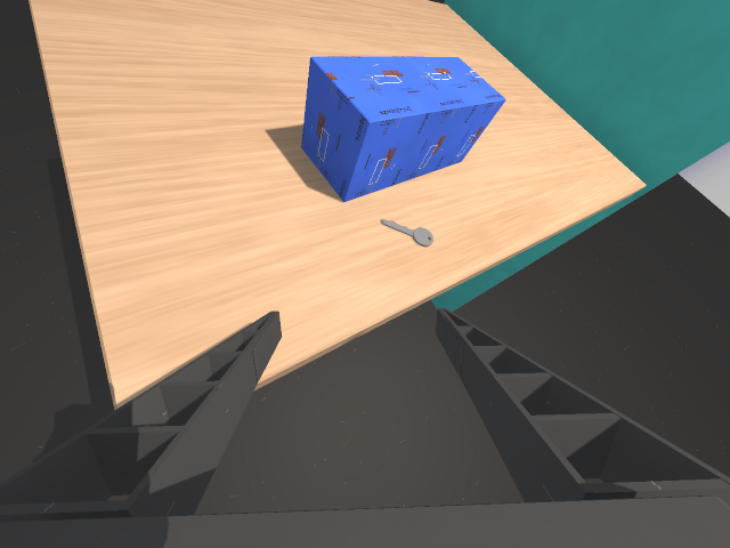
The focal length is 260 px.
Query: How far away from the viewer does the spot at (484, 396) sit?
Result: I'd say 99 millimetres.
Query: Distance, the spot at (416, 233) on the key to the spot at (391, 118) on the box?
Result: Roughly 101 millimetres.
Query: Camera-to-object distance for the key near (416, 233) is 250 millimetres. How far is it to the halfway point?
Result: Going by the figure you gave, it's 125 millimetres.
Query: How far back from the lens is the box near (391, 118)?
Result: 189 millimetres from the camera.
